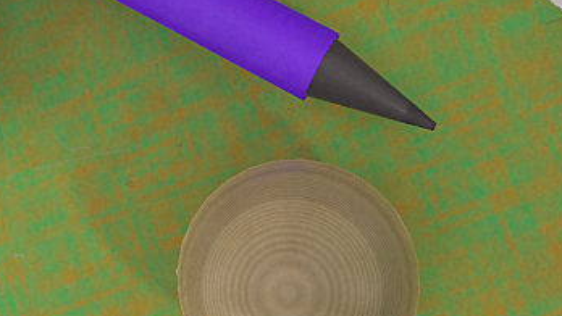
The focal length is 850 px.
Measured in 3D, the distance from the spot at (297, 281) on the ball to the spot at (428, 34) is 6.7 centimetres.
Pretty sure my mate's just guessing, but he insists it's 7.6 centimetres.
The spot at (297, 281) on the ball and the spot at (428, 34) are 6.7 centimetres apart.
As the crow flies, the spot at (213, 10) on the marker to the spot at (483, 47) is 5.5 centimetres.
